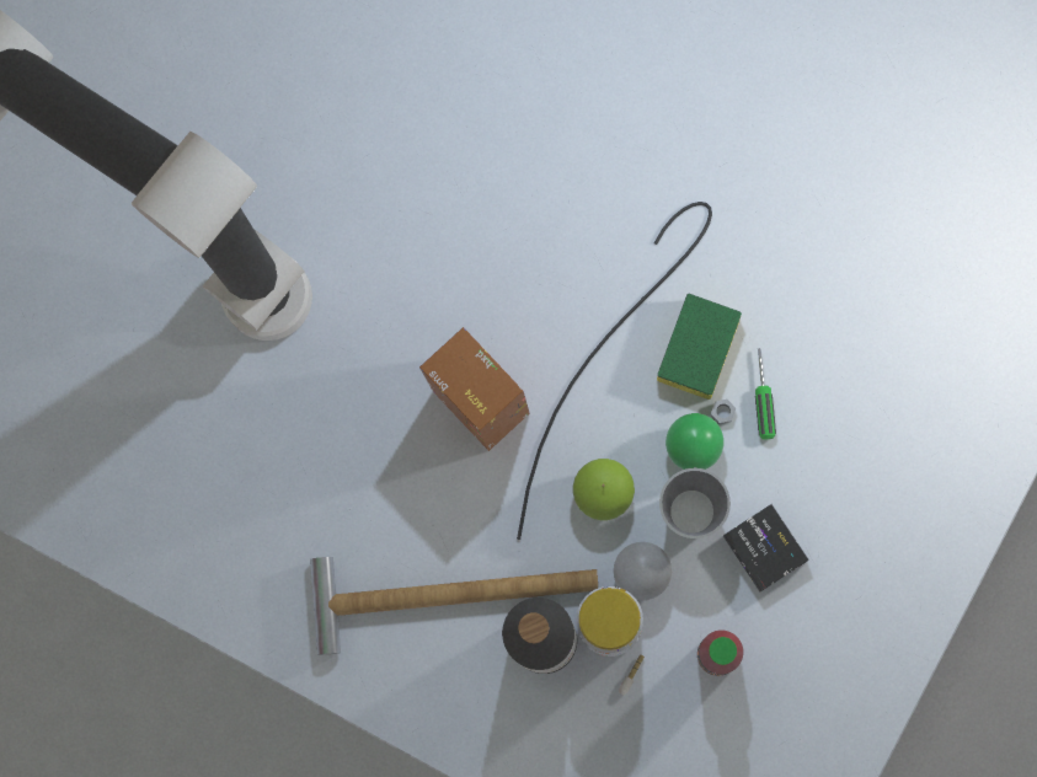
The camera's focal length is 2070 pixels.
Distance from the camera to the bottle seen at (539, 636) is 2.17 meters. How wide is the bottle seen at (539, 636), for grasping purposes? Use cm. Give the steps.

Depth ≈ 217.0 cm (given)
Endpoints: (512, 608), (567, 663)
Apparent span = √((567 - 512)² + (663 - 608)²) = 78 px
Actual span = depth × apparent span / focal length = 217.0 × 78 / 2070 = 8.2 cm
